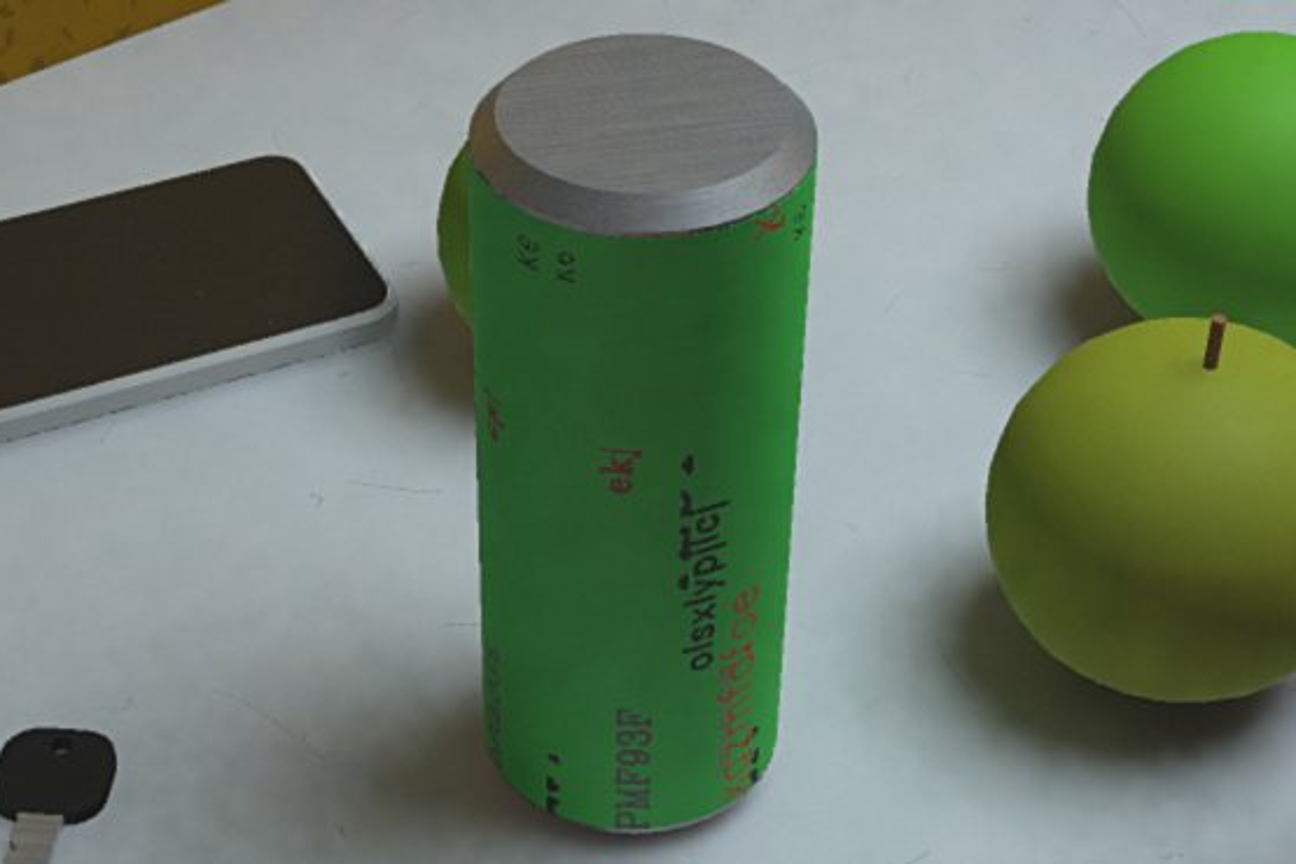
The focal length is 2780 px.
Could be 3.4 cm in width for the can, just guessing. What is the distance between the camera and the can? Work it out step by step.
Physical span: about 5.1 cm
Edges: (477, 433), (797, 433)
Span in the image = 797 - 477 = 320 px
Depth = focal length * physical span / span in the image = 2780 * 5.1 / 320 = 44.3 cm
